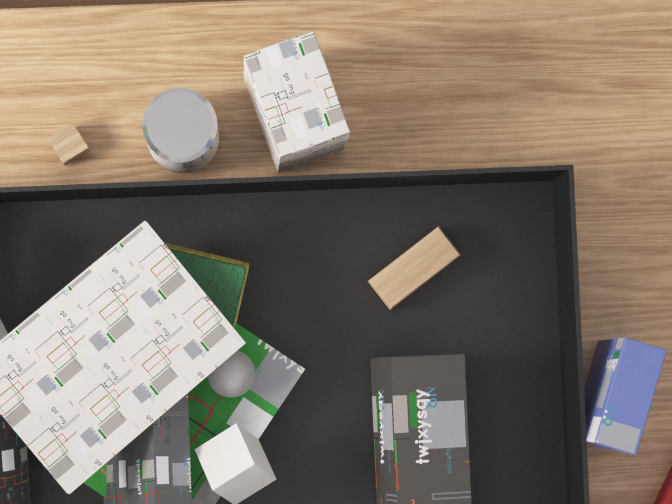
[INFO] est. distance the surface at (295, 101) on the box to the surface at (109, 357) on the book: 0.9 ft.
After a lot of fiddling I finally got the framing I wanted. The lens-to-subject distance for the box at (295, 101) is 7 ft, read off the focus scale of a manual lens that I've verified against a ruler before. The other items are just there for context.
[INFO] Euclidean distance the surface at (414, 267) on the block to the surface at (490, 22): 0.8 ft.
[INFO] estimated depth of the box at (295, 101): 7 ft.
